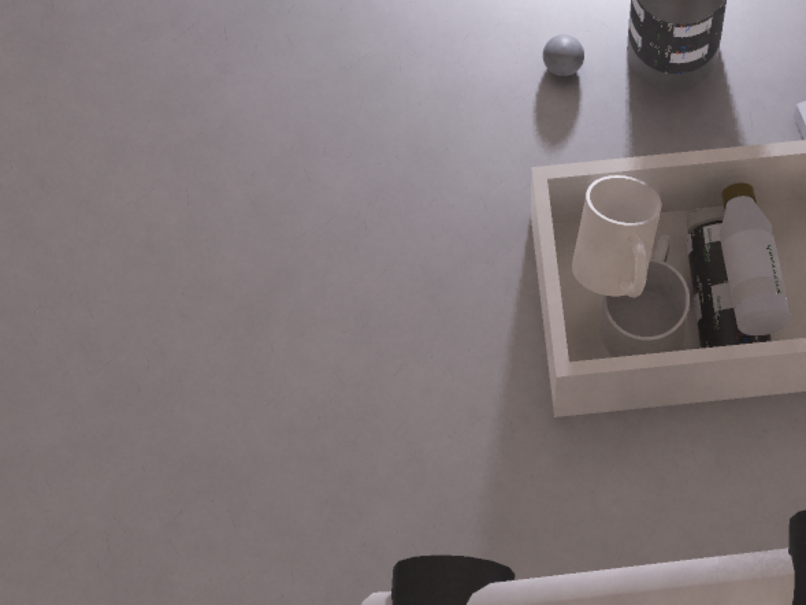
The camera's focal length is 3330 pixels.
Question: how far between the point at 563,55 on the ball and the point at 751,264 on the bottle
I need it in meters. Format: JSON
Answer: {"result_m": 0.3}

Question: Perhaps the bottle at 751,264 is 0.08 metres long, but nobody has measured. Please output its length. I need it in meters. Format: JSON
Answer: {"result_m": 0.15}

